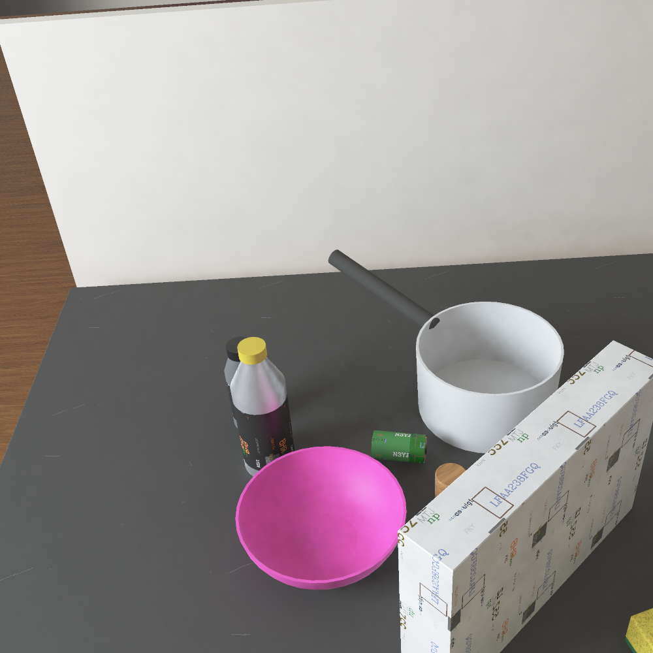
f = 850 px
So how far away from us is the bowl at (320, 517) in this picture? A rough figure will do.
93 cm.
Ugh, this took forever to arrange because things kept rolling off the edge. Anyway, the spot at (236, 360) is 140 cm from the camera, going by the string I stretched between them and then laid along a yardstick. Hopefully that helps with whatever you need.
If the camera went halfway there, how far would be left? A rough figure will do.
70 cm.
